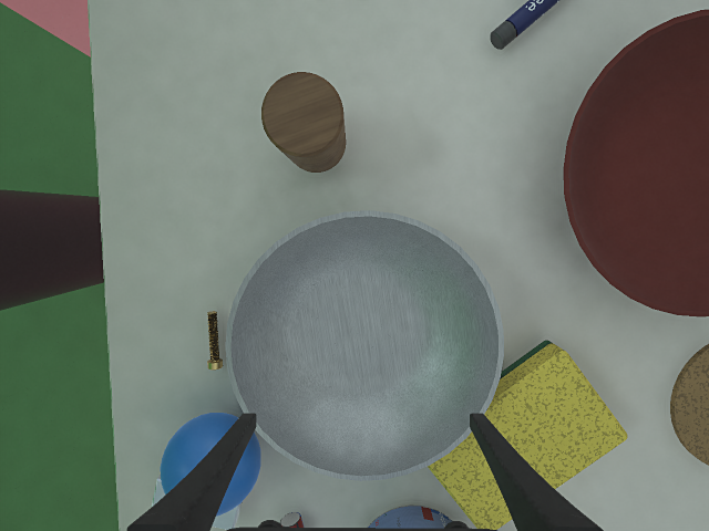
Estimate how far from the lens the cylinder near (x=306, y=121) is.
Around 7.4 inches.
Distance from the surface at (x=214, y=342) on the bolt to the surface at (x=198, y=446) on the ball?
Around 2.4 inches.
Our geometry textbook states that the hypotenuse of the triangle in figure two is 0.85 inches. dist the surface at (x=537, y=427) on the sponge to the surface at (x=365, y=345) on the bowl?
Around 4.5 inches.
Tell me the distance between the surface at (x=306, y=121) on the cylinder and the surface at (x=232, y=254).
Around 4.4 inches.
